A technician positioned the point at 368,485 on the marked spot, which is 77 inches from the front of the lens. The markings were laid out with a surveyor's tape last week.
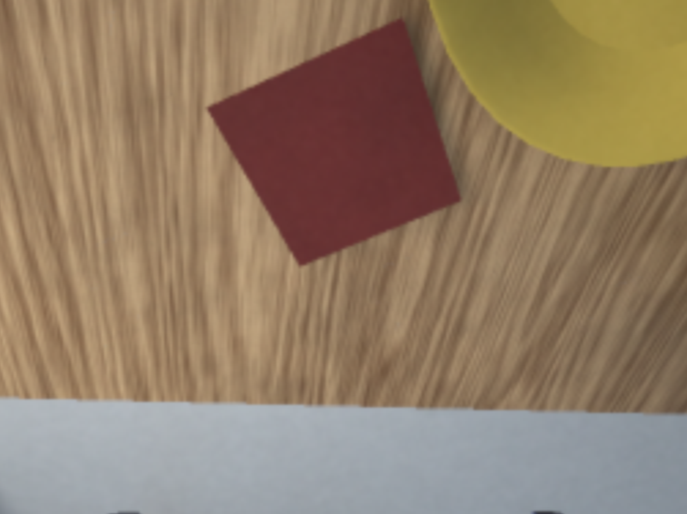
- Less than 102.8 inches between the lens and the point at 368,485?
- Yes
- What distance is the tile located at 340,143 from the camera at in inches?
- 12.6 inches
